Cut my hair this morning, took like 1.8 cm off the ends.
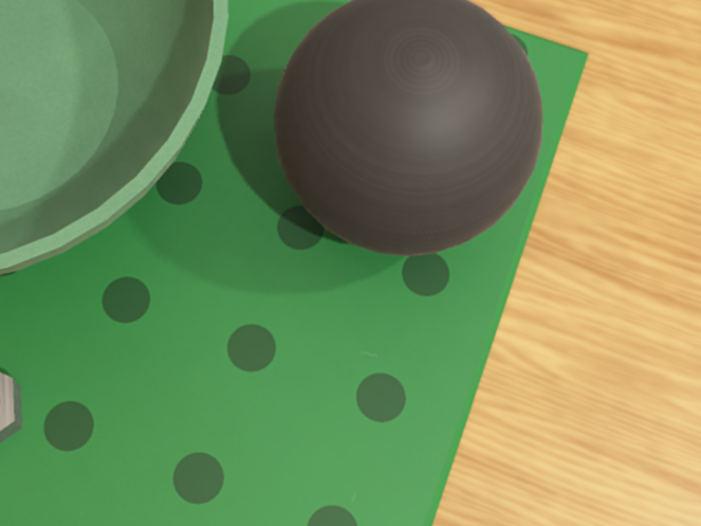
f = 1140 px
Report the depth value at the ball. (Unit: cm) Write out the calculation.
True size: about 5.4 cm
Edges: (312, 215), (502, 25)
Size in pixels = sqrt((502 - 312)^2 + (215 - 25)^2) = 269 px
Distance = focal length * true size / size in pixels = 1140 * 5.4 / 269 = 22.9 cm
